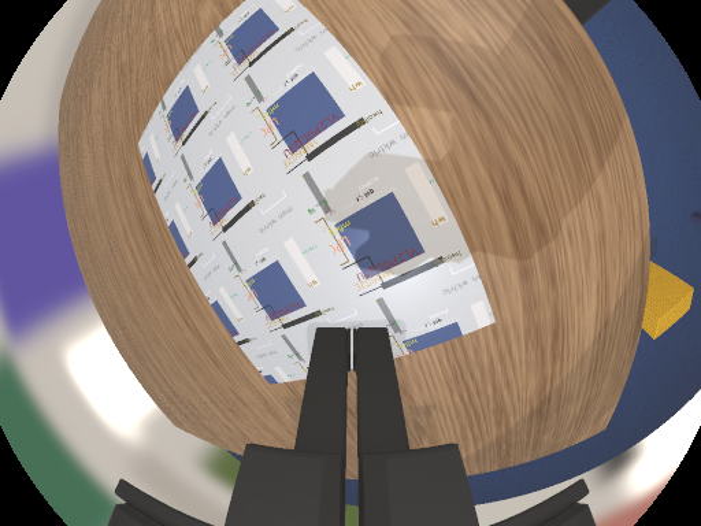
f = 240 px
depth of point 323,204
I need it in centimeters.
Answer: Estimated at 13.4 centimeters.
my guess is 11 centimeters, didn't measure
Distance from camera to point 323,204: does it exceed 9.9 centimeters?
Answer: yes
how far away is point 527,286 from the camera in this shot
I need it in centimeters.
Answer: About 11.5 centimeters.
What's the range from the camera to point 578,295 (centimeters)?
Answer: 10.5 centimeters from the camera.
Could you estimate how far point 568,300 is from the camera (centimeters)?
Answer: That's 10.8 centimeters.
